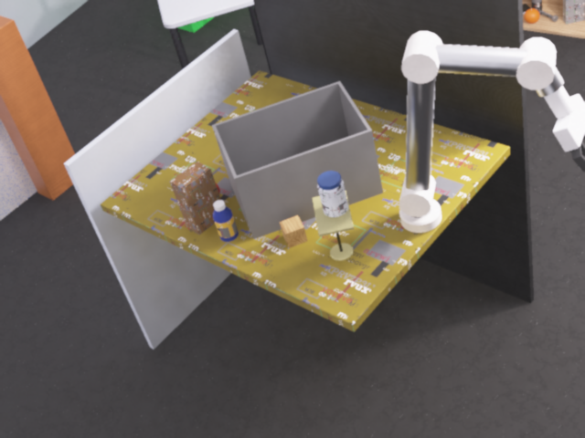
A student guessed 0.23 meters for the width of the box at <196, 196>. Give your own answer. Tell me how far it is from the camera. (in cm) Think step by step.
Actual span ≈ 11.0 cm
Endpoints: (179, 205), (217, 191)
Span in pixels = √((217 - 179)² + (205 - 191)²) = 40 px
Focal length ≈ 940 px
Depth = focal length × actual span / span in pixels = 940 × 11.0 / 40 = 258.5 cm
